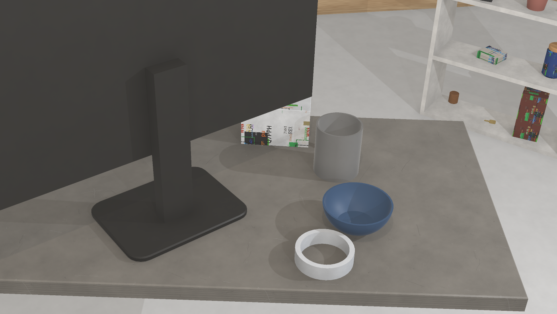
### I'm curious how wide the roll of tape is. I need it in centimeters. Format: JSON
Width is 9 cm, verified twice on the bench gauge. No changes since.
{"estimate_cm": 9}

